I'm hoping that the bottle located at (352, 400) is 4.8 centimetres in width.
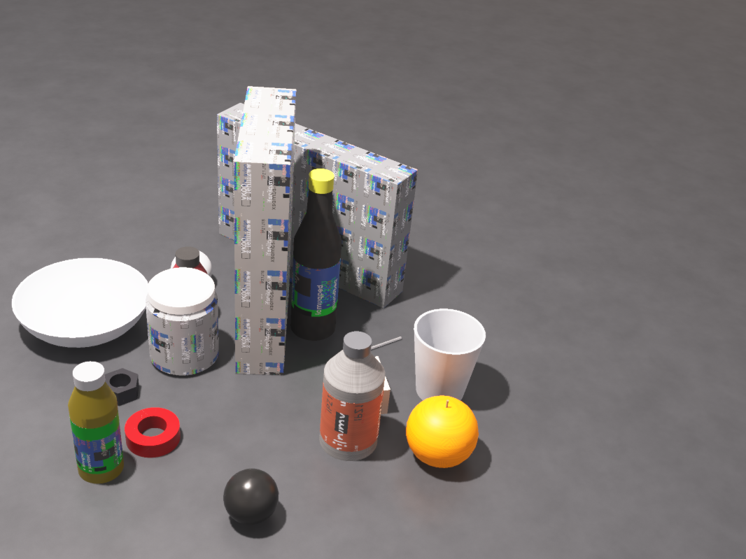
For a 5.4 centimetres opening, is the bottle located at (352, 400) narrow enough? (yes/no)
no
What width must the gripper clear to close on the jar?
8.2 centimetres
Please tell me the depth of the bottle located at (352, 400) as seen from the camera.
97.6 centimetres
